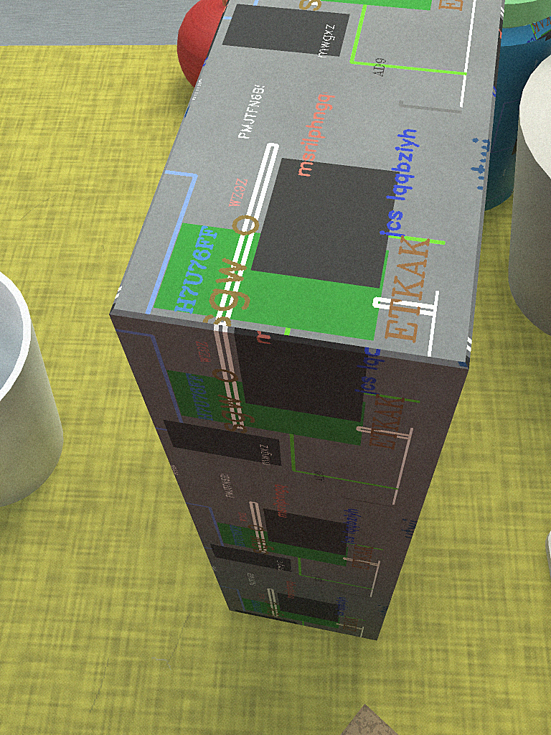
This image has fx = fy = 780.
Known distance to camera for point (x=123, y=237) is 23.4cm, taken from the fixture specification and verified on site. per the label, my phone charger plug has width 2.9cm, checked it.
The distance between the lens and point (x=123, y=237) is 23.4cm.
